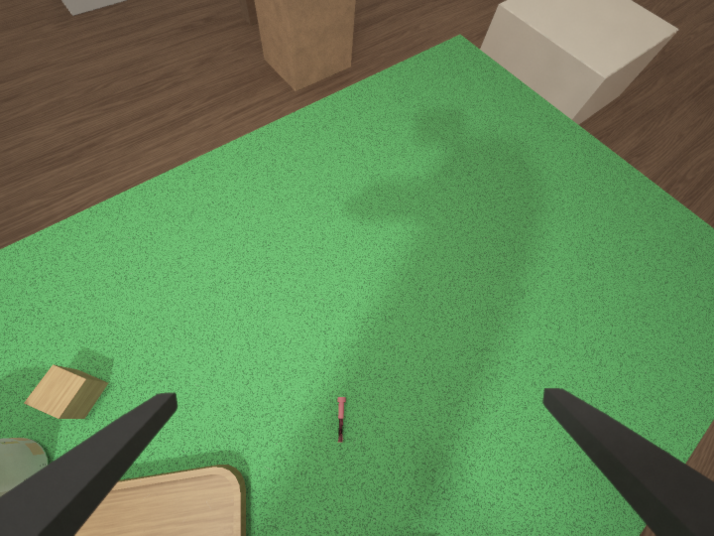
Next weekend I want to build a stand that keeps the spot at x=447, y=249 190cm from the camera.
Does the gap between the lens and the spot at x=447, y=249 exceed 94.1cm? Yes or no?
no
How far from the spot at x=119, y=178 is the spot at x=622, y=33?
about 210.5cm
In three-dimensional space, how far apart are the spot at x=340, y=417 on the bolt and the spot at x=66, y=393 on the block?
about 26.6cm
